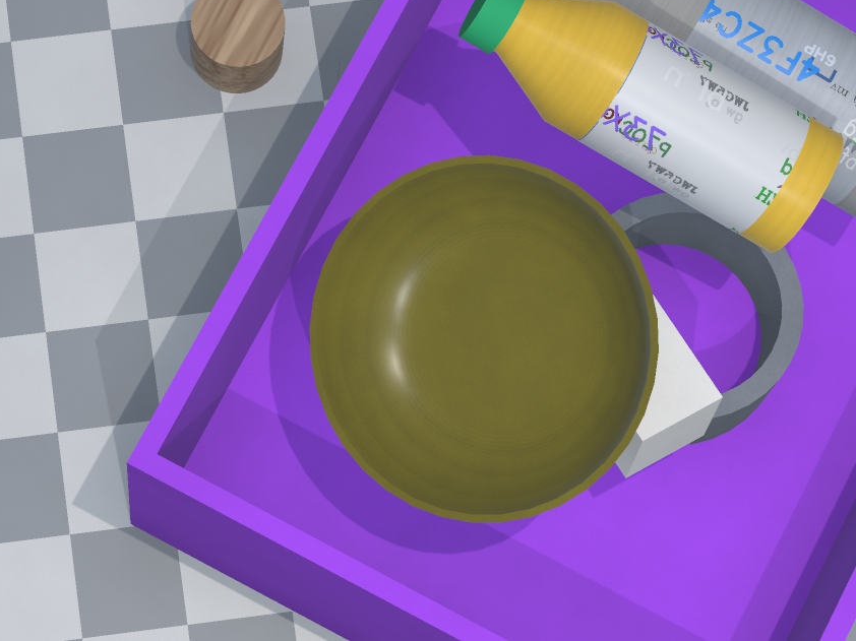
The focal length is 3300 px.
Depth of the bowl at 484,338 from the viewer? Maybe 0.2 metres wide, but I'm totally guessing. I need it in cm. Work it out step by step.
Physical size ≈ 13.6 cm
Edges: (310, 338), (658, 338)
Size in pixels = 658 − 310 = 348 px
Depth = focal length × physical size ÷ size in pixels = 3300 × 13.6 ÷ 348 = 129.0 cm
